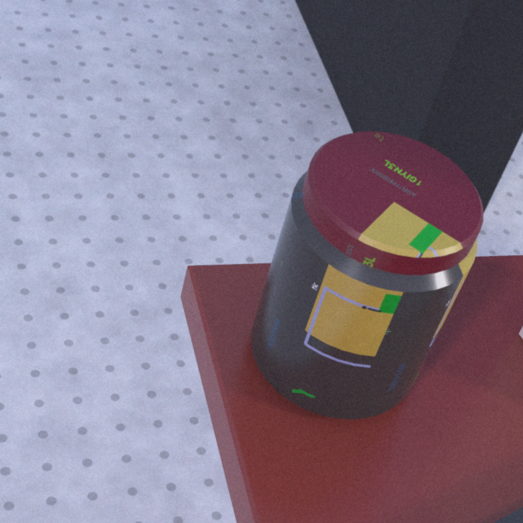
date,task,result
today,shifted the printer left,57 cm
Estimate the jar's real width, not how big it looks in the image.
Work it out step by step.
Distance from the camera ≈ 48.2 cm
Edges: (275, 249), (453, 303)
Span in the image = √((453 − 275)² + (303 − 249)²) = 186 px
Focal length ≈ 1050 px
Physical span = distance from the camera × span in the image ÷ focal length = 48.2 × 186 ÷ 1050 = 8.5 cm
